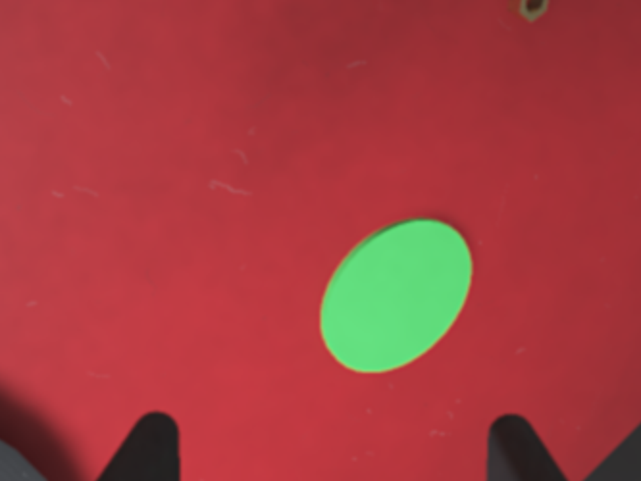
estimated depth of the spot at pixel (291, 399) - 33.3 cm
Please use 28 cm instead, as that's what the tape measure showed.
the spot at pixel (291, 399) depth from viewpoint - 28 cm
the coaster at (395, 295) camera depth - 27.6 cm
